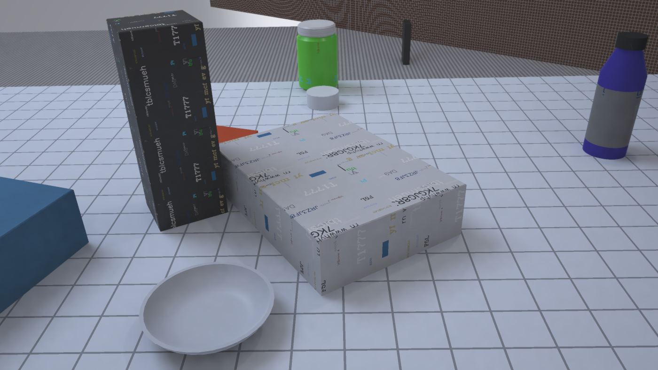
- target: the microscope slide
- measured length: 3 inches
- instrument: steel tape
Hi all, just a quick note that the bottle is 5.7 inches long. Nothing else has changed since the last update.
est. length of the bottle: 5.7 inches
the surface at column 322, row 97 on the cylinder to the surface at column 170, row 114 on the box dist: 13.3 inches
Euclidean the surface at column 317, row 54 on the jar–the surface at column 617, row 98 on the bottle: 16.5 inches
